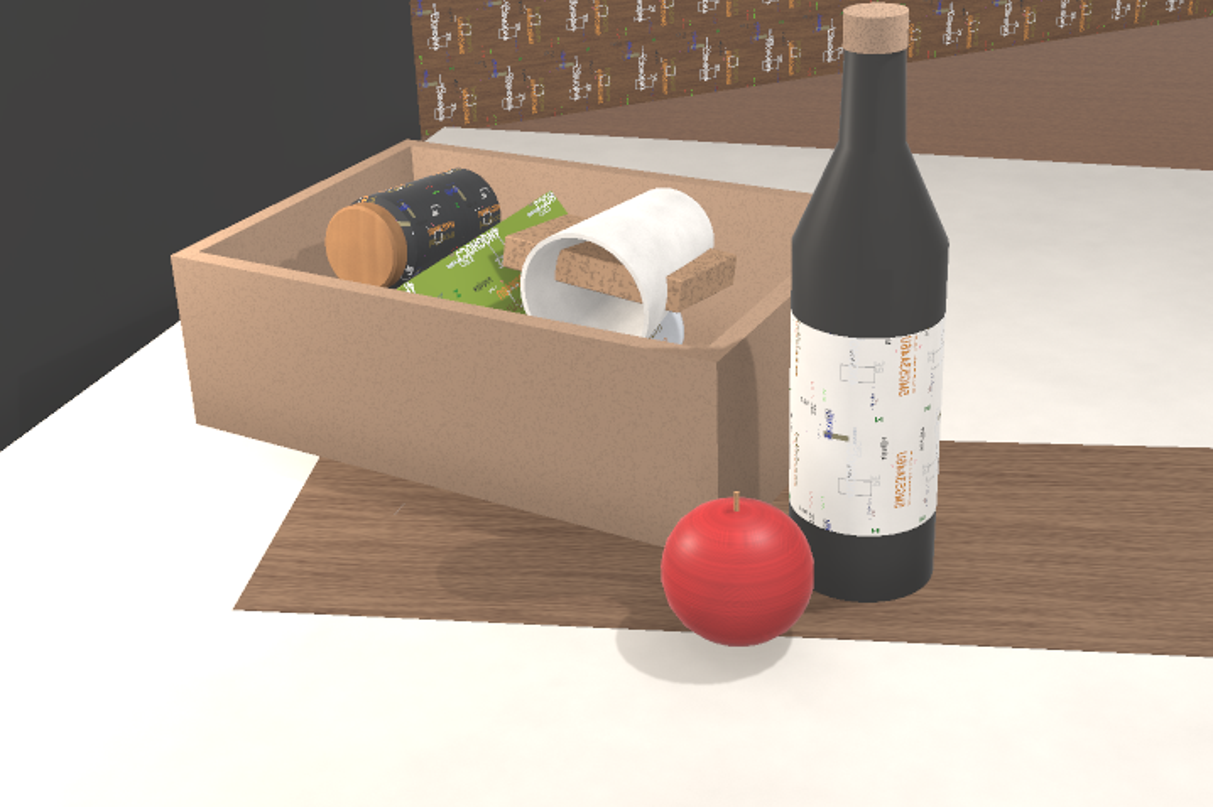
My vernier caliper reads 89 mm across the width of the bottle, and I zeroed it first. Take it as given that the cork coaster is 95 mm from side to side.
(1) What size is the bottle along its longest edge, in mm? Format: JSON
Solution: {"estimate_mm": 370}
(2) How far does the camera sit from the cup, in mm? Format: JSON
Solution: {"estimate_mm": 1157}
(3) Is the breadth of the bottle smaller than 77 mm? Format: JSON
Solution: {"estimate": false}
